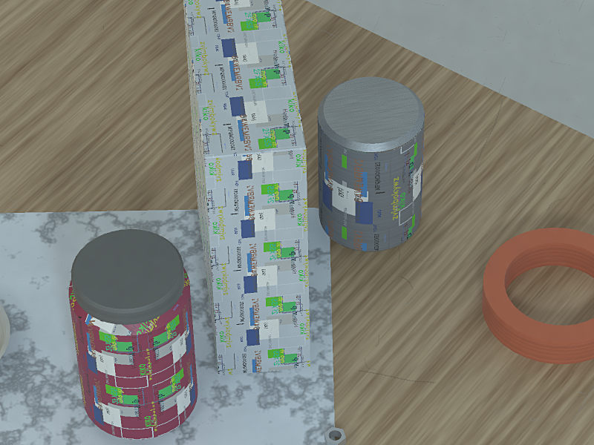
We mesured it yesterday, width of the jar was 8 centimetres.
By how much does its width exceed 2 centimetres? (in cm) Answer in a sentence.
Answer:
That comes to 6 centimetres.
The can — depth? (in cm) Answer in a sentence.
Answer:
In camera coordinates, the can has a depth of 167 centimetres.
